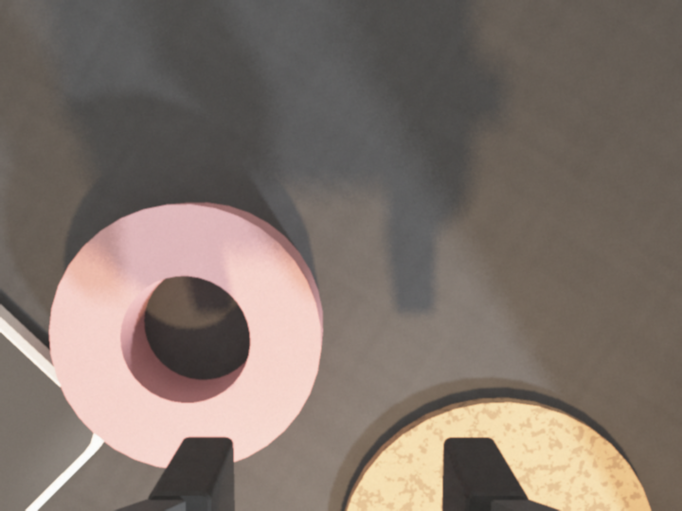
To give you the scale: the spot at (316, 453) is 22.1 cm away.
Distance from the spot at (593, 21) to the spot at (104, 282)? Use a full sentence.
The spot at (104, 282) and the spot at (593, 21) are 17.7 cm apart.
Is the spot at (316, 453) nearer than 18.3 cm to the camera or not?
No.
